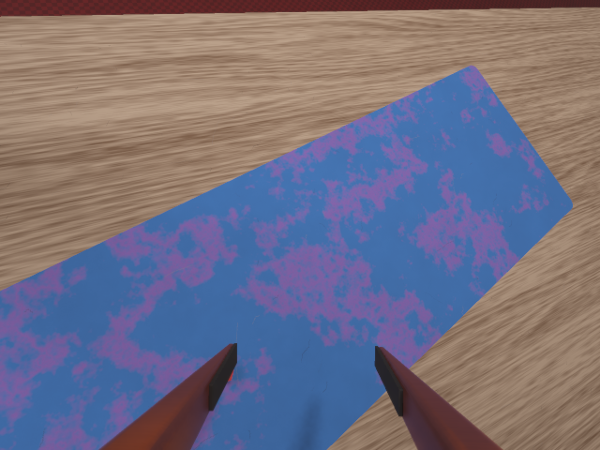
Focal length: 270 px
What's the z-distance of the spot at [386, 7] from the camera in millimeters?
1302 millimetres
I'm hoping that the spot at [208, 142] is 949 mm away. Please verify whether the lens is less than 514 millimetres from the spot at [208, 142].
yes
